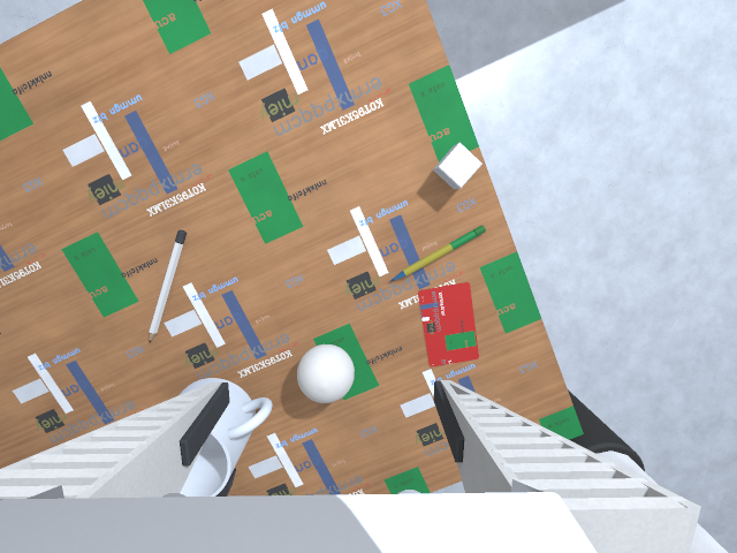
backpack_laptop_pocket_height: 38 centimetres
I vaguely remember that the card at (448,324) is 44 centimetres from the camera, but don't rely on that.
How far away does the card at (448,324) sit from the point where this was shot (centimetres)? 38.1 centimetres
